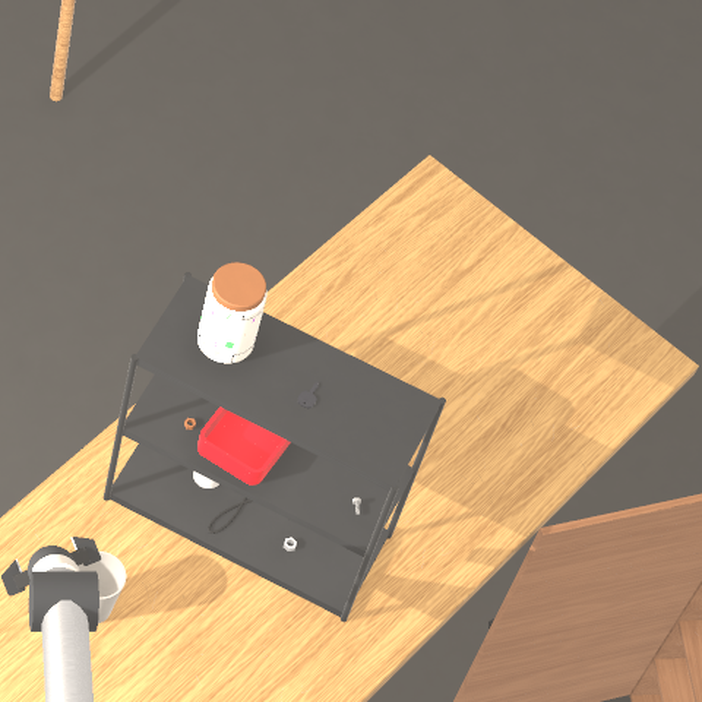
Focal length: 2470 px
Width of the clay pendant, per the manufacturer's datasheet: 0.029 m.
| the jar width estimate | 0.08 m |
